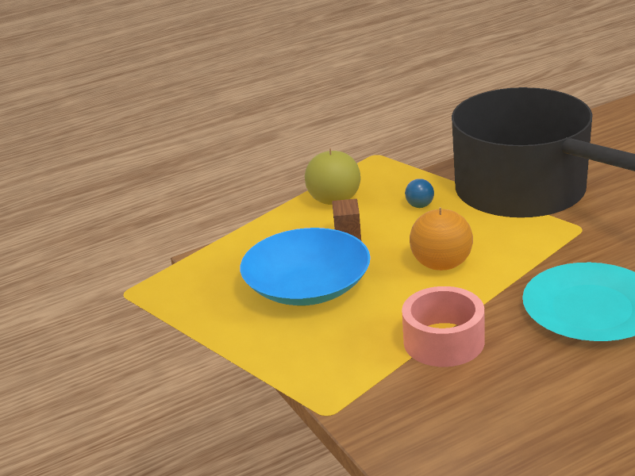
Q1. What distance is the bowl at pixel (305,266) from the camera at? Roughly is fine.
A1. 1.4 metres.

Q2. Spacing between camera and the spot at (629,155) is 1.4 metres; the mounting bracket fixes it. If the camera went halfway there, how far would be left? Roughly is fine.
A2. 0.7 metres.

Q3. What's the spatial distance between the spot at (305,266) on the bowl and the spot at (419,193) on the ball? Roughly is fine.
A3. 0.2 metres.

